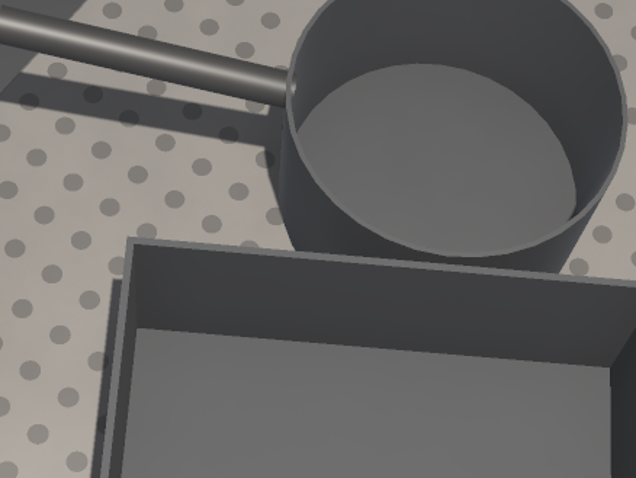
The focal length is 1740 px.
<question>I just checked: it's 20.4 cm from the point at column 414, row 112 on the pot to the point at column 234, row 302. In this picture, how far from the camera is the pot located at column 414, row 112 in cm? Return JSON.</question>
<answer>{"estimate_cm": 113.9}</answer>
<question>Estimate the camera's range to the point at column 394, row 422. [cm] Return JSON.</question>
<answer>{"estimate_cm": 104.5}</answer>
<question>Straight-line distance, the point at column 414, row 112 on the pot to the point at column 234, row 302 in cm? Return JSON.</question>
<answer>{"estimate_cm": 20.4}</answer>
